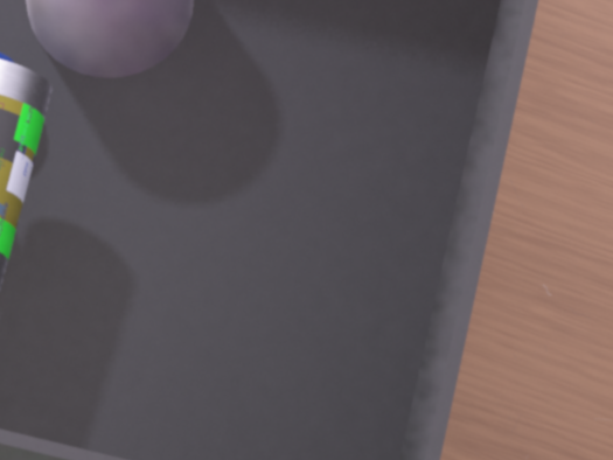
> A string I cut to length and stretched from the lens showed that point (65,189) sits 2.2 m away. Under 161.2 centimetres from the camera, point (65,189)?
no
